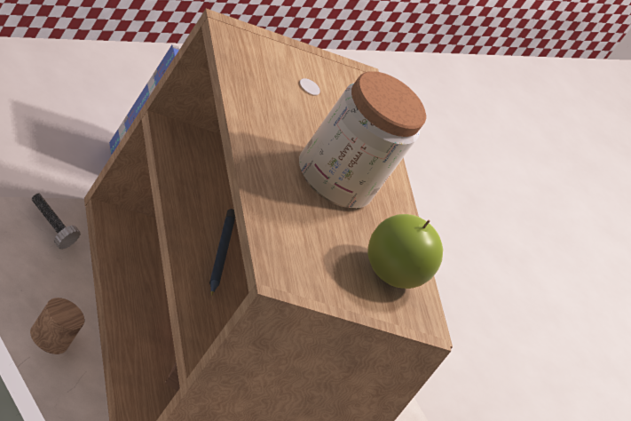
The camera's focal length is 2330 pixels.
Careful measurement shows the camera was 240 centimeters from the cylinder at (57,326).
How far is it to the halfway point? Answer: 120 centimeters
